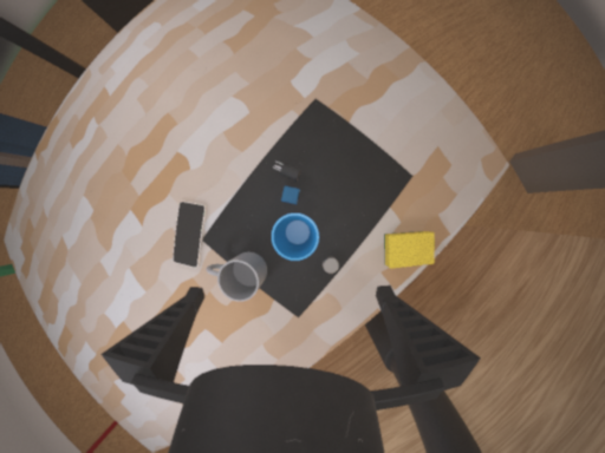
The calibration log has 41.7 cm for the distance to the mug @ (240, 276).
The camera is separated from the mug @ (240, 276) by 41.7 cm.
